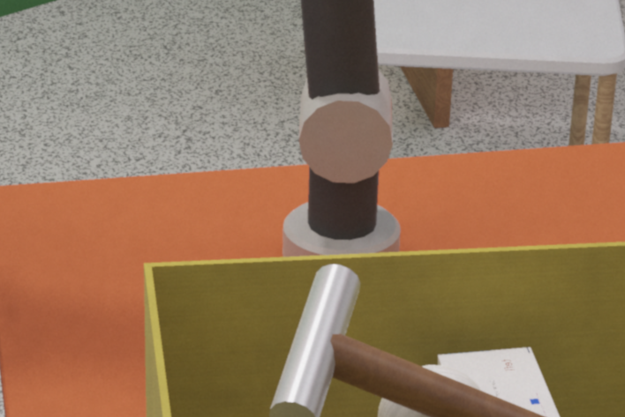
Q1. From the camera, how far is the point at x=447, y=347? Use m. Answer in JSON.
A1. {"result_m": 1.326}

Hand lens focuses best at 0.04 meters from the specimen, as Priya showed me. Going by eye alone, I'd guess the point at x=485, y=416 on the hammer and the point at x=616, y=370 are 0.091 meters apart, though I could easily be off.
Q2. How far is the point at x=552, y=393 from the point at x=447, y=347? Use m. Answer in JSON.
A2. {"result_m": 0.084}

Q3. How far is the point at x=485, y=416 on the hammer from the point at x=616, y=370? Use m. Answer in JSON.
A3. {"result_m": 0.24}

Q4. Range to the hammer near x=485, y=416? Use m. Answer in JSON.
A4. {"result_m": 1.138}

